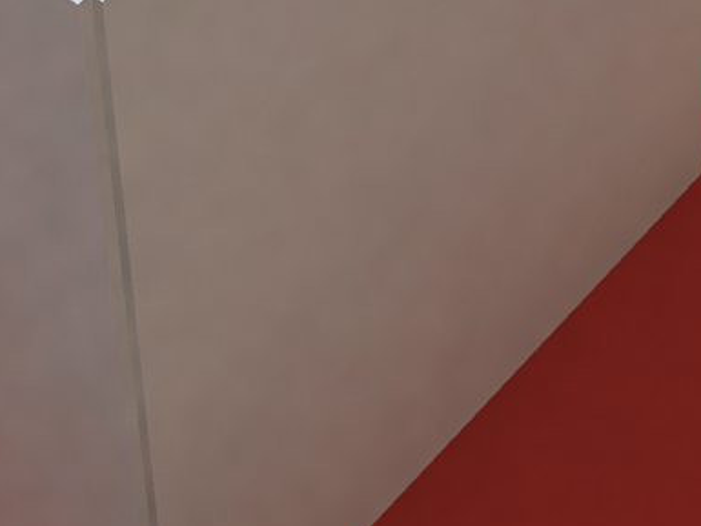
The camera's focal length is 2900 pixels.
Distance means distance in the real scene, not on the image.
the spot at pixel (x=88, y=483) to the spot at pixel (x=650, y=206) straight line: 297 mm
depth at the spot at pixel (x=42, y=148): 724 mm
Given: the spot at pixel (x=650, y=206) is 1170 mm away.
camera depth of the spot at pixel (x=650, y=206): 1170 mm
